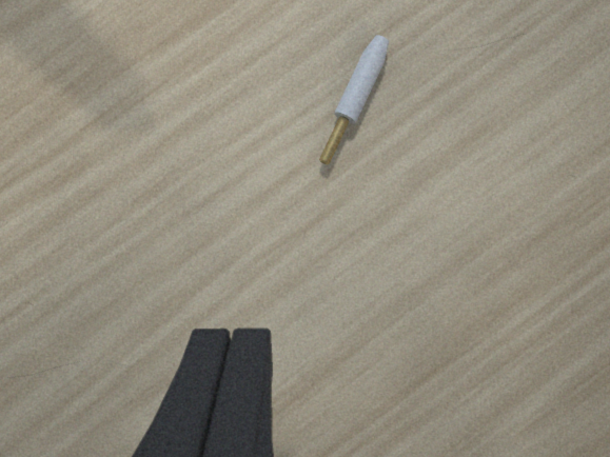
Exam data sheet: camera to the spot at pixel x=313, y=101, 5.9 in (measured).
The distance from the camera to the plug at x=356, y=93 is 5.6 in.
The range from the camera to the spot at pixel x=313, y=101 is 5.9 in.
